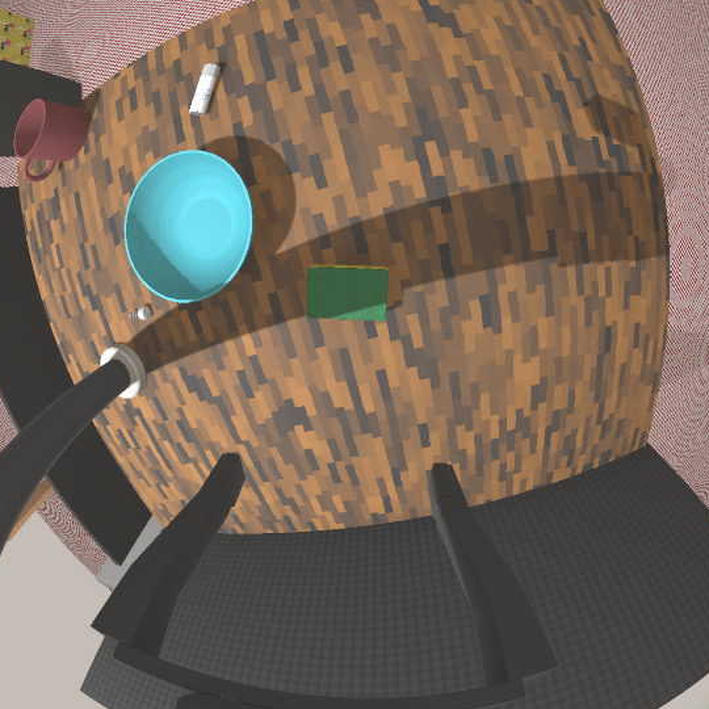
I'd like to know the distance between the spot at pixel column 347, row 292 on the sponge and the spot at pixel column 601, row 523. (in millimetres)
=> The spot at pixel column 347, row 292 on the sponge and the spot at pixel column 601, row 523 are 532 mm apart.
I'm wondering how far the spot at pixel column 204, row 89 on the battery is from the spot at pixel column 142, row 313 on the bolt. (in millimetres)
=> A straight line from the spot at pixel column 142, row 313 on the bolt to the spot at pixel column 204, row 89 on the battery would be 309 mm long.
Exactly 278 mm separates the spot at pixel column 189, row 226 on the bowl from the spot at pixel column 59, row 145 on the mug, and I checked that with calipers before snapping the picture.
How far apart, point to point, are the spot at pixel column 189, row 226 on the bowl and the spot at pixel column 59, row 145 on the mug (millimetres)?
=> Measured in 3D, the distance from the spot at pixel column 189, row 226 on the bowl to the spot at pixel column 59, row 145 on the mug is 278 mm.
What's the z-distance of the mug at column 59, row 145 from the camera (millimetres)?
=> Relative to the camera, the mug at column 59, row 145 sits at a depth of 265 mm.
